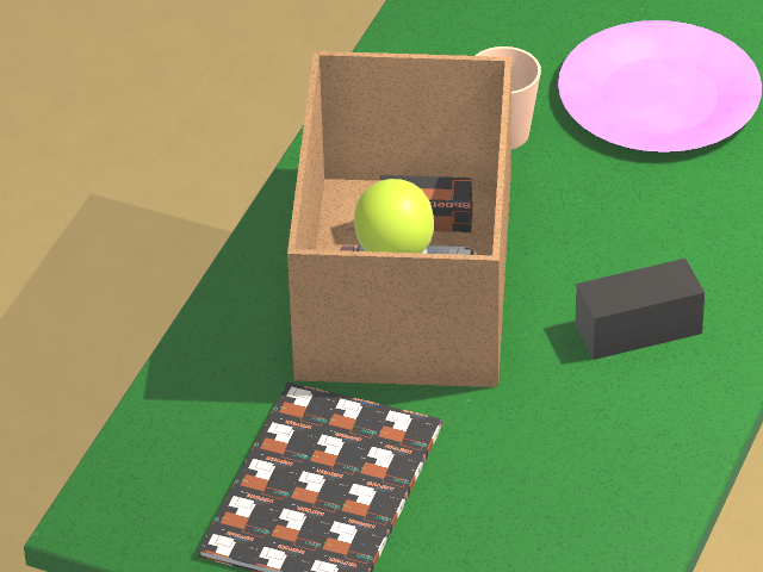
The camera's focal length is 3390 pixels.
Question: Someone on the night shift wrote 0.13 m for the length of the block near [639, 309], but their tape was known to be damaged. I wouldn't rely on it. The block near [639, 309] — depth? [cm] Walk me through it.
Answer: Real size ≈ 12.9 cm
Edges: (576, 323), (704, 293)
Size in pixels = √((704 − 576)² + (323 − 293)²) = 131 px
Distance = focal length × real size / size in pixels = 3390 × 12.9 / 131 = 333.8 cm
